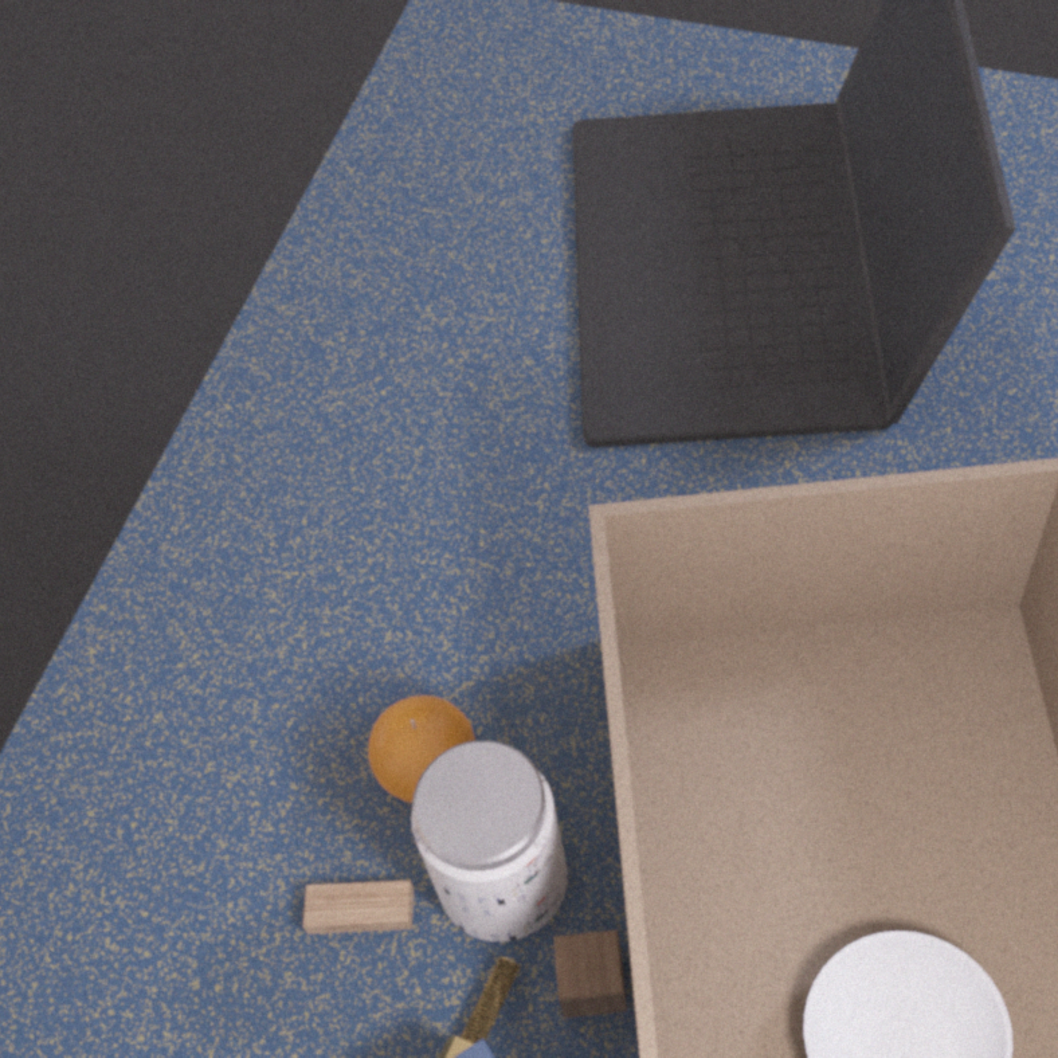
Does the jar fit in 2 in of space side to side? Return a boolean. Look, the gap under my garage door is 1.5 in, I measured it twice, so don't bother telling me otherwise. false
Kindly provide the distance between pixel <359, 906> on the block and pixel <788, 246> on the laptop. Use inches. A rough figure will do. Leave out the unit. 25
